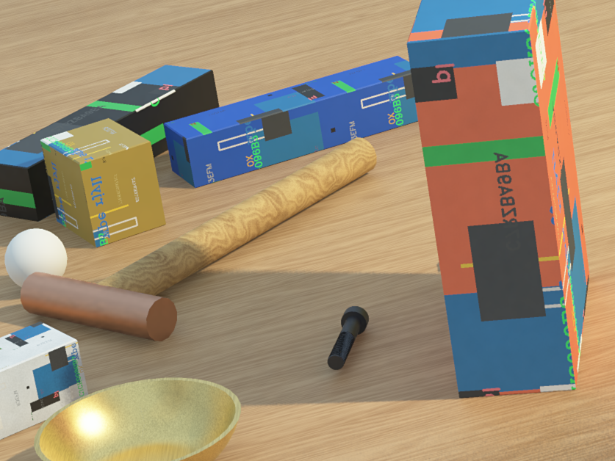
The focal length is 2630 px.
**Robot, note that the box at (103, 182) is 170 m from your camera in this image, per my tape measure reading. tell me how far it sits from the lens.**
I think there's been a mix-up: it looks like 173 centimeters, not 170 m.

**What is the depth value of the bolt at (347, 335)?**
152 centimeters

